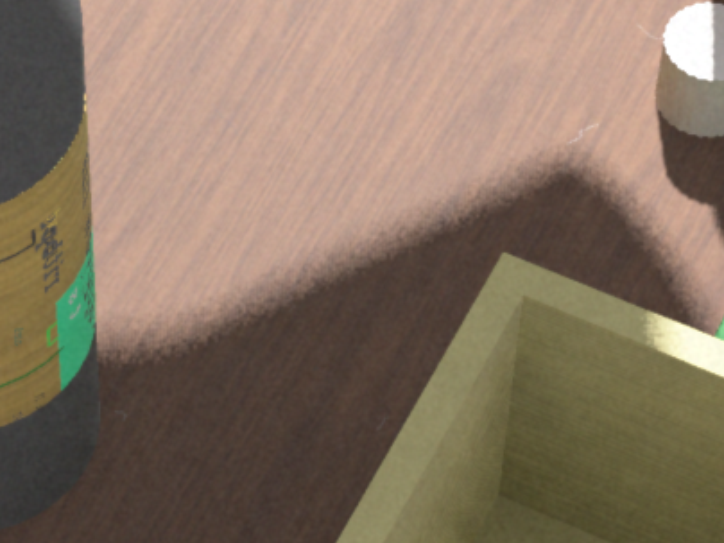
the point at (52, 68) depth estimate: 65.9 centimeters
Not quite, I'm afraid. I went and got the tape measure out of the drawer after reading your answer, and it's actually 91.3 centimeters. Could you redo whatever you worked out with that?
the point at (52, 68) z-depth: 91.3 centimeters
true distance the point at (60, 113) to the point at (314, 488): 19.2 centimeters
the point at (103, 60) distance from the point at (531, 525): 22.4 centimeters
